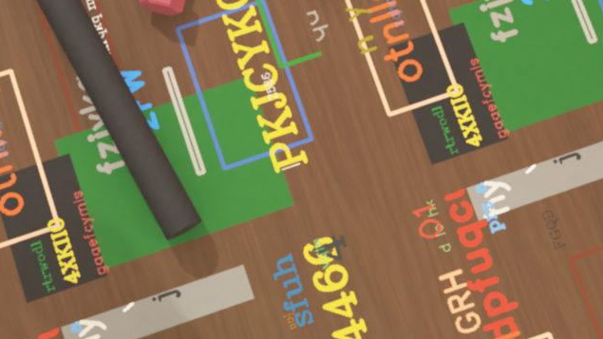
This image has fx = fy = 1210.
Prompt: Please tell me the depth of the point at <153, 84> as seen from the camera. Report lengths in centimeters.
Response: around 78.3 centimetres

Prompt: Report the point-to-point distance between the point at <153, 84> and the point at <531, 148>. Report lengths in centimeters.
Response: around 24.8 centimetres

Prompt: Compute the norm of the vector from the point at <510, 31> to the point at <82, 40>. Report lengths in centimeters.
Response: around 27.9 centimetres

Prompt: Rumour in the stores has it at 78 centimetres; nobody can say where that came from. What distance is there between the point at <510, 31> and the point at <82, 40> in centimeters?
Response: around 27.9 centimetres

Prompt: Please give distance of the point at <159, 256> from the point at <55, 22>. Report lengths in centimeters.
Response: around 16.3 centimetres

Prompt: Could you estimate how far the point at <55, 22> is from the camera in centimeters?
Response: around 76.5 centimetres

